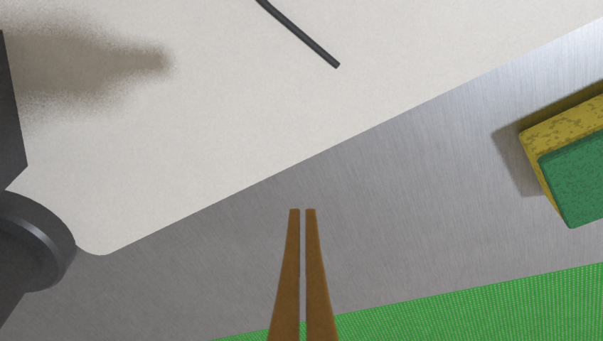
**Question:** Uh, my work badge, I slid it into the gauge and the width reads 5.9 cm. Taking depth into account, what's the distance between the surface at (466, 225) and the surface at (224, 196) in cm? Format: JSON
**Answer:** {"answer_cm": 16.7}

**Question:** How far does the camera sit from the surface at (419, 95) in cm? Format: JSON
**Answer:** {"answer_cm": 22.2}

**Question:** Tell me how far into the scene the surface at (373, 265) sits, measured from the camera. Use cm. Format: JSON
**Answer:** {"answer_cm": 30.7}

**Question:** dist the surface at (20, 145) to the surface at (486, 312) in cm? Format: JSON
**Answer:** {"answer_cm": 160.7}

